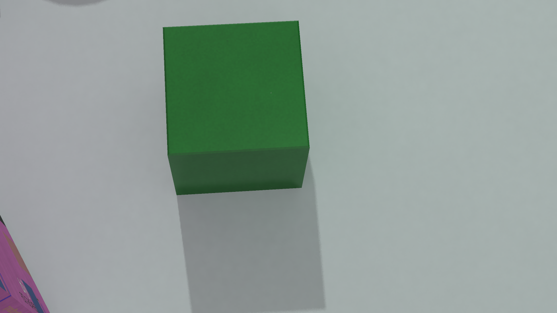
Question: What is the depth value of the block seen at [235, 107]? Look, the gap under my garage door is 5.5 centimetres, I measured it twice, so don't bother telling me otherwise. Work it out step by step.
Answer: Real size ≈ 4.1 cm
Opposite edges: (166, 111), (305, 104)
Size in the image = √((305 - 166)² + (111 - 104)²) = 139 px
Focal length ≈ 970 px
Distance from the camera = focal length · real size / size in the image = 970 · 4.1 / 139 = 28.6 cm
